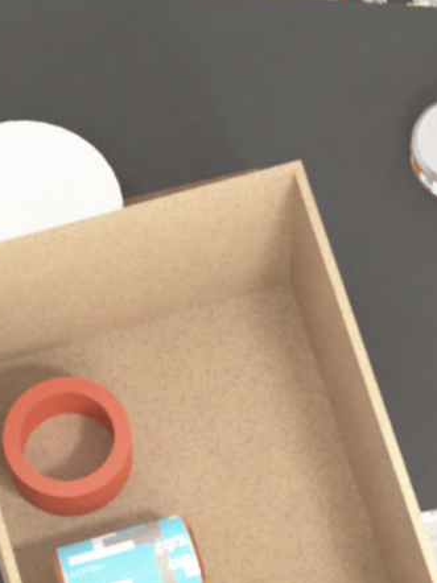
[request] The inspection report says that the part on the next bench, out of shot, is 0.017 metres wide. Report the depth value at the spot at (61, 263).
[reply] The distance from the camera to the spot at (61, 263) is 2.46 metres.
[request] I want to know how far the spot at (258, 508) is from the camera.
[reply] The scene depth at the spot at (258, 508) is 2.55 metres.
